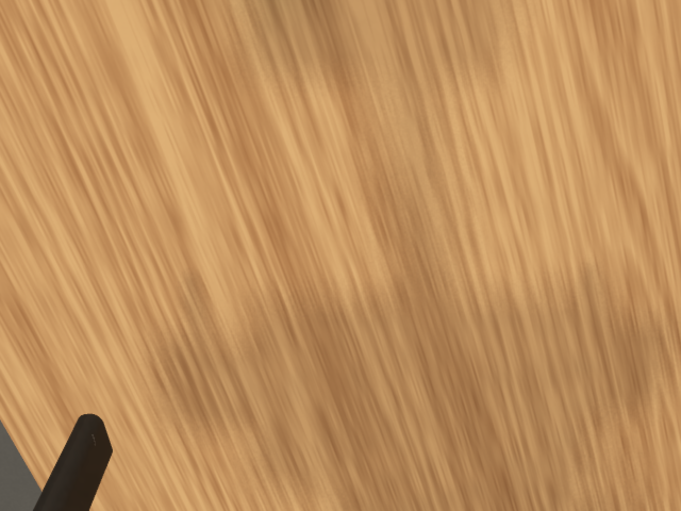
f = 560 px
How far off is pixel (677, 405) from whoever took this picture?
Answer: 158 mm
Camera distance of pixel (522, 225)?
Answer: 141 mm
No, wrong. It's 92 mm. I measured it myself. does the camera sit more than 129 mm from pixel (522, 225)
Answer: Nope
